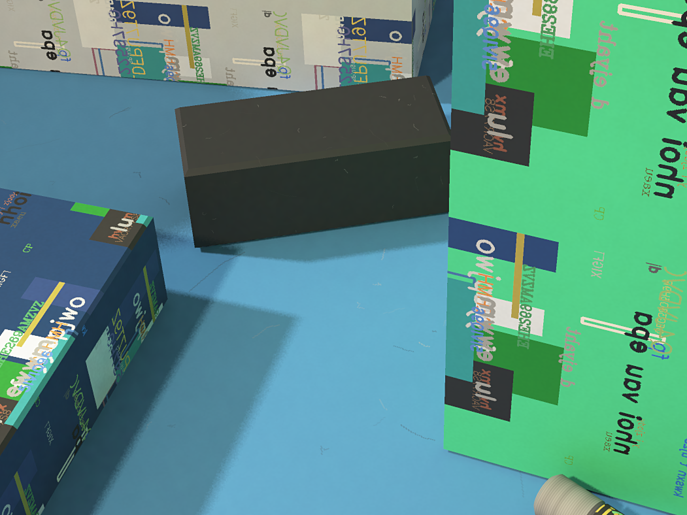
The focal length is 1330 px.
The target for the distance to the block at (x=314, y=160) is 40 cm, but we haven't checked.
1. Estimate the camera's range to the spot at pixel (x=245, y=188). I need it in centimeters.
31.8
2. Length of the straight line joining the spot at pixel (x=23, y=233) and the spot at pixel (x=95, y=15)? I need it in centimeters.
9.8
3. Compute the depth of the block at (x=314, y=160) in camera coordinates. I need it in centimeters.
31.6
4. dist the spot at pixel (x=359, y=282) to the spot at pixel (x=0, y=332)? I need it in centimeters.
8.7
